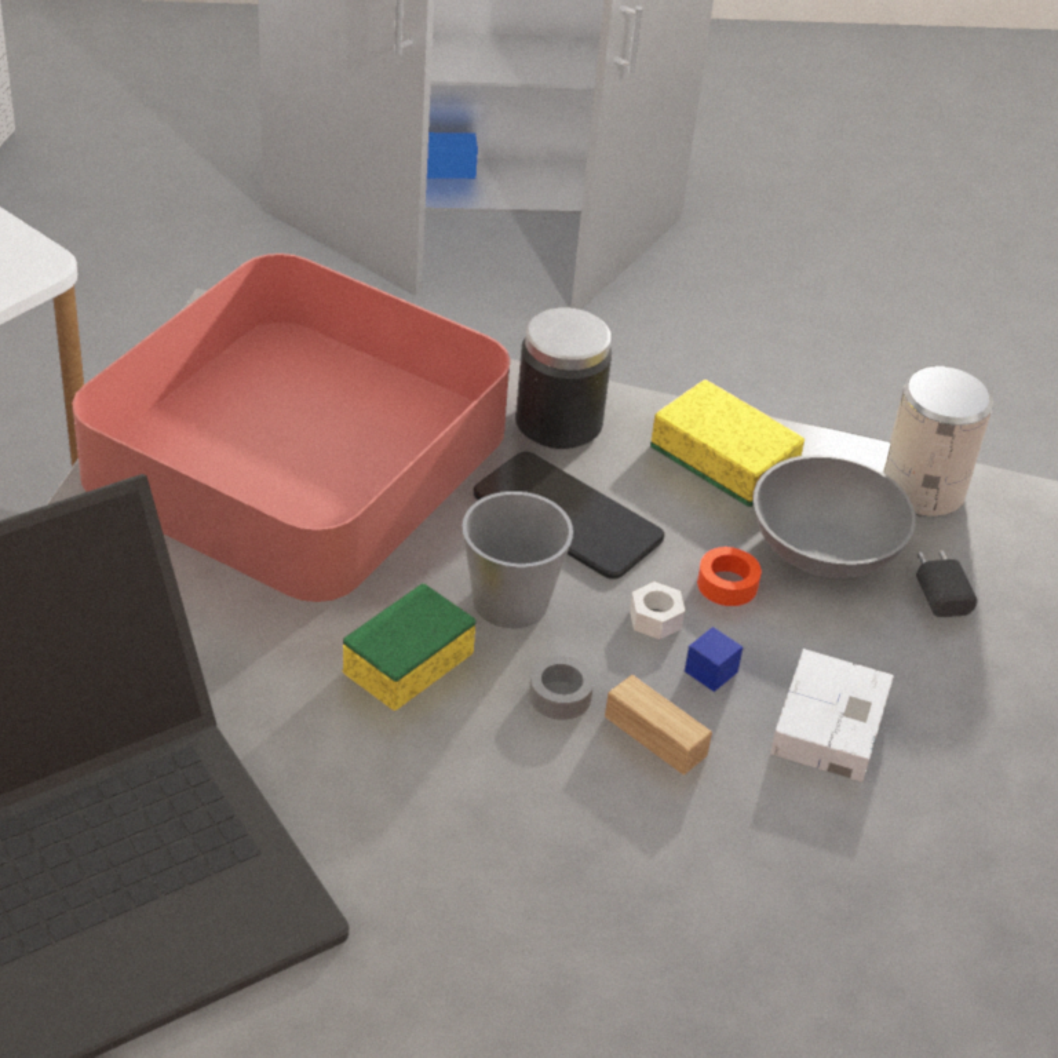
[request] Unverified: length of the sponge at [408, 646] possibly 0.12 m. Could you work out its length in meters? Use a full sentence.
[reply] The span of the sponge at [408, 646] along its longest direction is 0.1 m.
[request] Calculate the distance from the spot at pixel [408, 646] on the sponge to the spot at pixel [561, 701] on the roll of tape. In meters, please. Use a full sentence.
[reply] The straight-line distance between the spot at pixel [408, 646] on the sponge and the spot at pixel [561, 701] on the roll of tape is 0.12 m.
